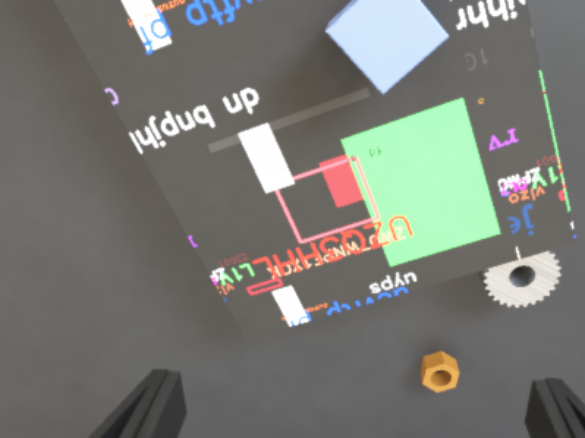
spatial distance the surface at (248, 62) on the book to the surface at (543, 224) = 14 centimeters.
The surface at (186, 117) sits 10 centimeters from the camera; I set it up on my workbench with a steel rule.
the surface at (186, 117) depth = 10 centimeters.
